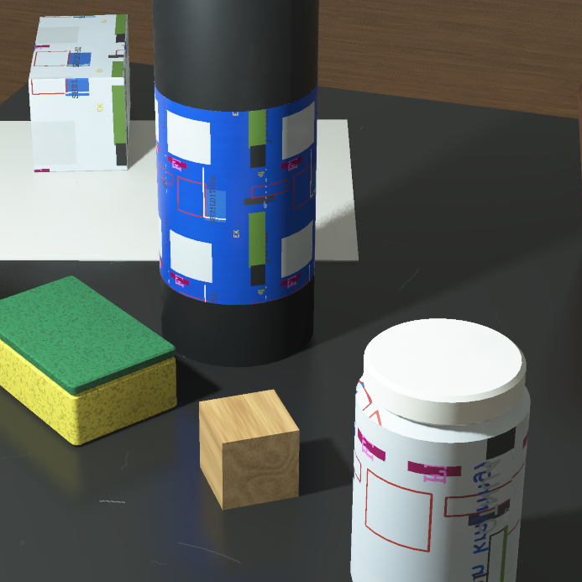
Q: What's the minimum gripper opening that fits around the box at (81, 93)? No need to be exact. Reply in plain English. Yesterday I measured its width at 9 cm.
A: Width-wise, the box at (81, 93) comes in at 9 cm.
